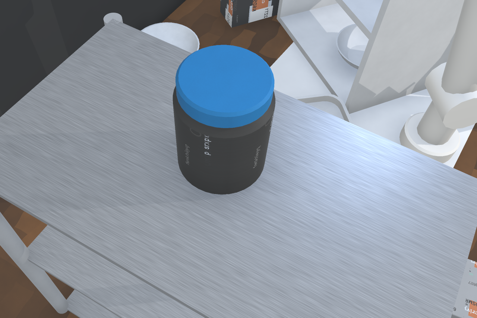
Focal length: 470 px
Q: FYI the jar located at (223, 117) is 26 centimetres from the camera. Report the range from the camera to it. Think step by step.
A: Distance ≈ 26.0 cm (given)
There's nothing to calculate: the depth is 26.0 cm.
